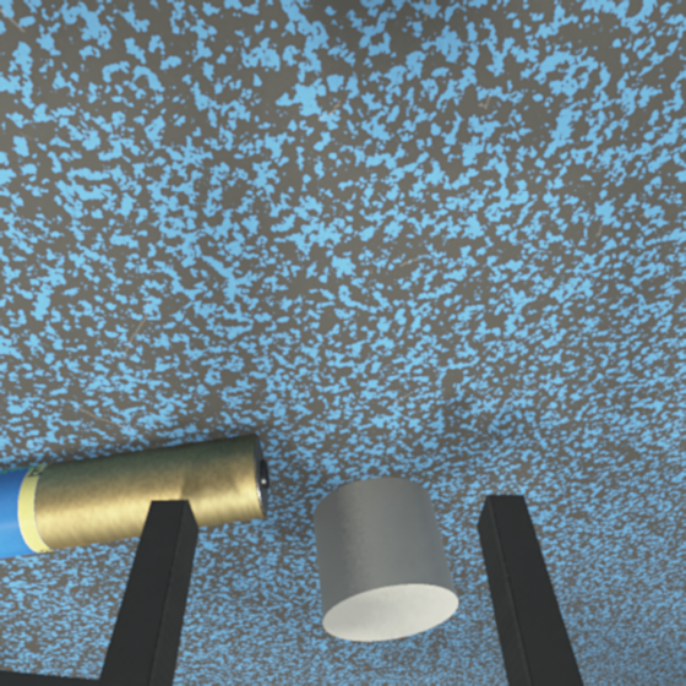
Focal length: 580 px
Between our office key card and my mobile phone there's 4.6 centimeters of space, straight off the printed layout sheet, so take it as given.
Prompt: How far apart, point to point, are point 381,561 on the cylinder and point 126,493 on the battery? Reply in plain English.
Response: Around 6.8 centimeters, point to point.

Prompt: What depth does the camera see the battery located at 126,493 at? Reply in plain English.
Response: It's 13.5 centimeters away.

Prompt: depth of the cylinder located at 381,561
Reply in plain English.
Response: The depth is 15.4 centimeters.

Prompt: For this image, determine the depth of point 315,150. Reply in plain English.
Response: Roughly 9.9 centimeters from the viewpoint.

